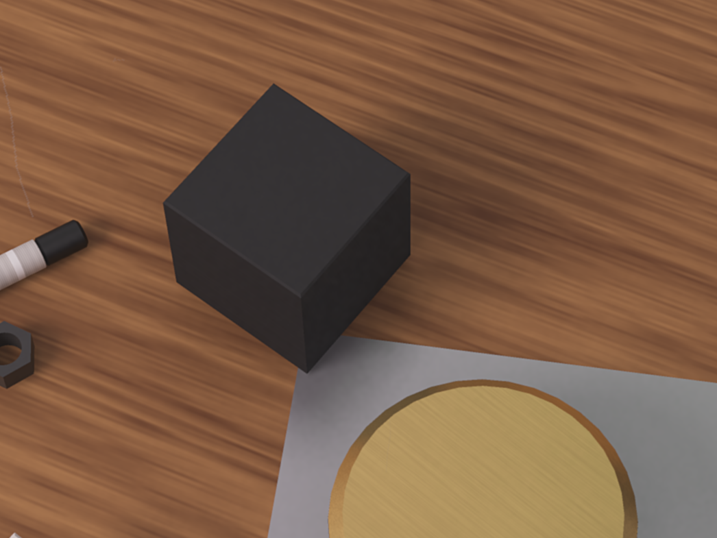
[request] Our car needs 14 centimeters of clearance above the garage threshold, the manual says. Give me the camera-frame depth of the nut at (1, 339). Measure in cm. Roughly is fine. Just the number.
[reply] 78
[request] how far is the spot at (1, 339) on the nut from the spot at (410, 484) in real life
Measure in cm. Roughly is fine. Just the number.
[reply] 14
